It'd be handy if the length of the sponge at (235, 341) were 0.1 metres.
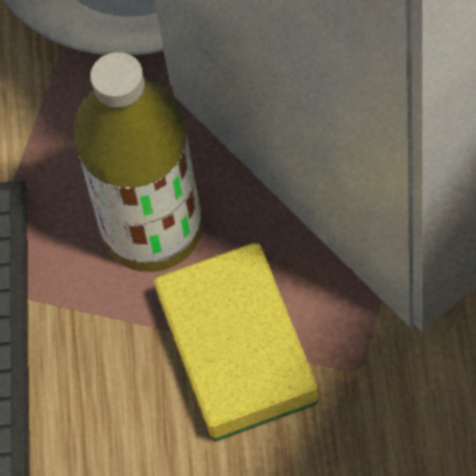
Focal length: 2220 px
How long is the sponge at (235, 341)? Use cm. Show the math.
Depth ≈ 142.5 cm
Edge pixels: (206, 260), (267, 421)
Size in pixels = √((267 − 206)² + (421 − 260)²) = 172 px
Real size = depth × size in pixels / focal length = 142.5 × 172 / 2220 = 11.0 cm
